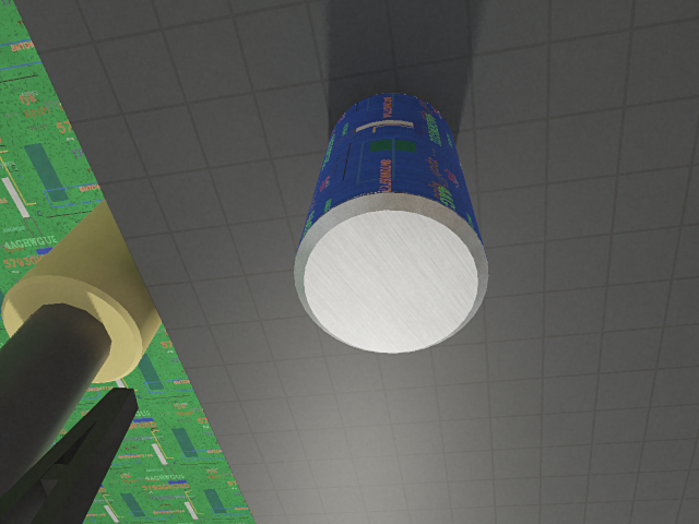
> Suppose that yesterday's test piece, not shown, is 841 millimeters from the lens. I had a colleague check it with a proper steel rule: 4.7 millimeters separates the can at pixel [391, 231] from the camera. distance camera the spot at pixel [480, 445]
~400 millimeters
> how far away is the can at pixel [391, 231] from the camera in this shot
About 166 millimeters, going by the photo. Is 4.7 millimeters a typo?
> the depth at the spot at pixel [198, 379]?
~382 millimeters
